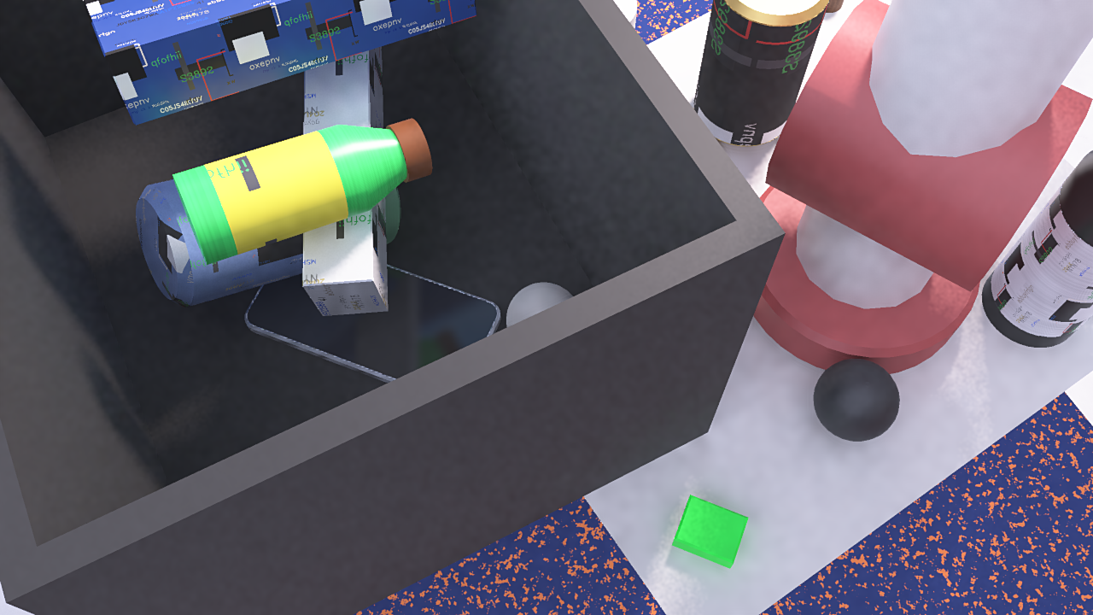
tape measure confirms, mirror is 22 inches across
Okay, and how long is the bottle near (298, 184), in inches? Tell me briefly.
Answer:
close to 4.7 inches
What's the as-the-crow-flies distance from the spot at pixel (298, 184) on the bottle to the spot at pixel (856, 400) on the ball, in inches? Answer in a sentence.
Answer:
My estimate is 12.3 inches.
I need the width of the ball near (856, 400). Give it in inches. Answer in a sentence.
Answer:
I'd put it at 1.8 inches.
